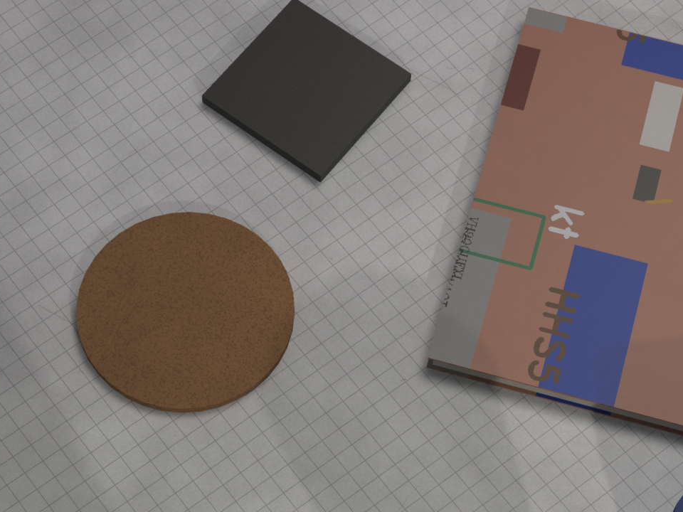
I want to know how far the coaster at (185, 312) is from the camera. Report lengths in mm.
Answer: about 789 mm
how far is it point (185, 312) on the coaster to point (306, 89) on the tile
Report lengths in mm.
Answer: about 113 mm
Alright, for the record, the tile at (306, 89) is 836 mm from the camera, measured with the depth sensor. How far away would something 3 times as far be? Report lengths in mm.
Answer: 2508 mm
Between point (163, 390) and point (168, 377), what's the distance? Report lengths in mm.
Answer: about 6 mm
